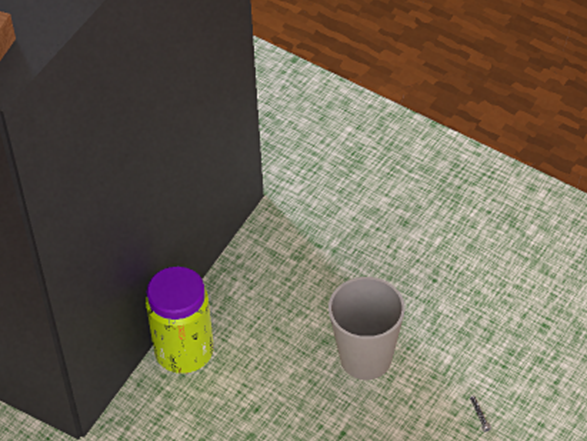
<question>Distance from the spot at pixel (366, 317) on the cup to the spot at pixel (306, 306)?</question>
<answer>0.08 meters</answer>
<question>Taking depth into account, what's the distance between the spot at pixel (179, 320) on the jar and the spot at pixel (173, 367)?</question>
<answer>0.08 meters</answer>
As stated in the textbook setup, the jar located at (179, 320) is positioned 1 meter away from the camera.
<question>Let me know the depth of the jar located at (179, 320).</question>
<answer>1 meter</answer>
